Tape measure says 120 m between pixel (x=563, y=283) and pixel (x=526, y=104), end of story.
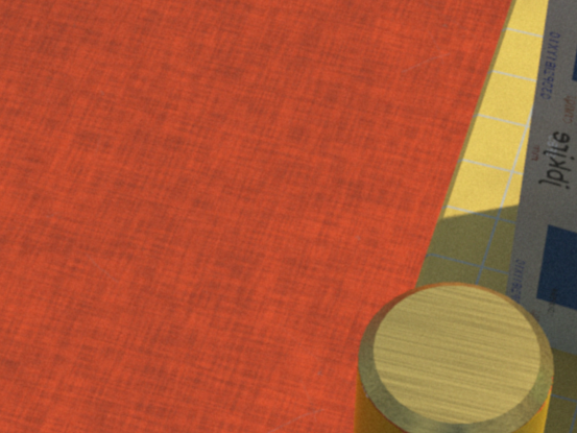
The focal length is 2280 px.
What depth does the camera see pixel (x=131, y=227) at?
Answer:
Approximately 1879 mm
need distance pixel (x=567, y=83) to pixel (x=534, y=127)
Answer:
Approximately 25 mm
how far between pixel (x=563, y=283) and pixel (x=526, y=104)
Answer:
About 116 mm, going by the photo. Is 120 m a typo?
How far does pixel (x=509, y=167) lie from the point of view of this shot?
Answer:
Approximately 828 mm
